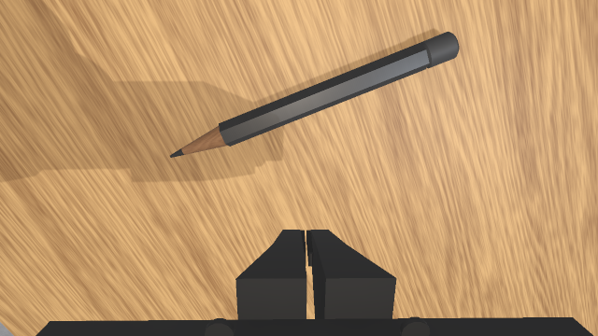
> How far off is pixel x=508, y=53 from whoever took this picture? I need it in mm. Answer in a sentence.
In camera coordinates, pixel x=508, y=53 has a depth of 138 mm.
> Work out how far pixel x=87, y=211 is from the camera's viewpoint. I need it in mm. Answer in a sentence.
The distance between the lens and pixel x=87, y=211 is 152 mm.
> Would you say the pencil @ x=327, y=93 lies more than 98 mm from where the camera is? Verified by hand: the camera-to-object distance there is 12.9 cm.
Yep.
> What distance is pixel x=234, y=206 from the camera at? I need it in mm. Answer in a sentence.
Relative to the camera, pixel x=234, y=206 sits at a depth of 155 mm.
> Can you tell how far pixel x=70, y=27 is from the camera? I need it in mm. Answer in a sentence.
Pixel x=70, y=27 has a depth from the camera of 125 mm.
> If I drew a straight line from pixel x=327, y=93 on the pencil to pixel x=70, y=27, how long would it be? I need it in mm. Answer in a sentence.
In the real scene, pixel x=327, y=93 on the pencil and pixel x=70, y=27 are separated by 103 mm, point to point.
